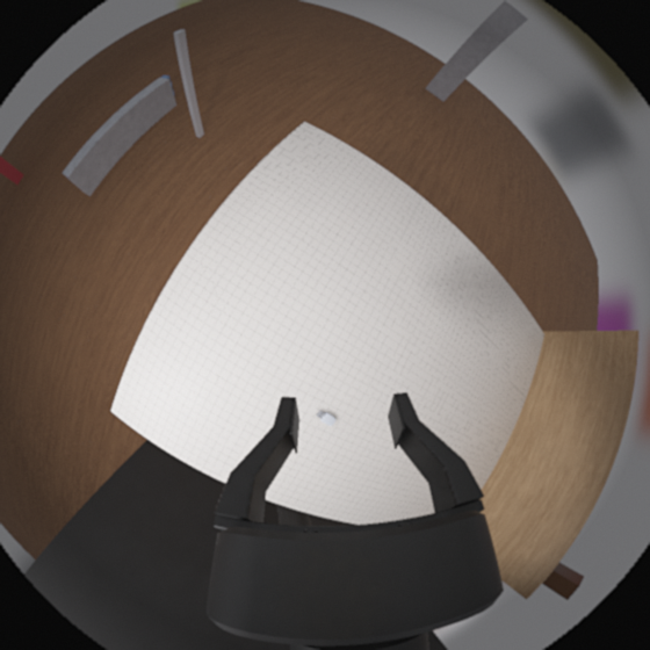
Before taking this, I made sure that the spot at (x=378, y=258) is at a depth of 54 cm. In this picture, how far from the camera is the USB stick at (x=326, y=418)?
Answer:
49.2 cm.
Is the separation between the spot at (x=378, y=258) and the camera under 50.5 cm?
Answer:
No.
